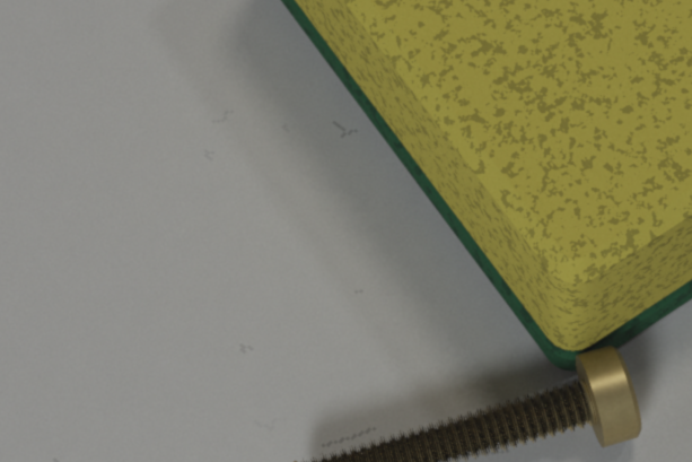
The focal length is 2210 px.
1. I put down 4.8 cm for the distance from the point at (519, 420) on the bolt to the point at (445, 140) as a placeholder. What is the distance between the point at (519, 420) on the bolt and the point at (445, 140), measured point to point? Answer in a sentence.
Measured point to point, the point at (519, 420) on the bolt and the point at (445, 140) are 3.4 cm apart.
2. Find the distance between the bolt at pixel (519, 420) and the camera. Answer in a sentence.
Measured from the camera, the bolt at pixel (519, 420) is 25.8 cm away.
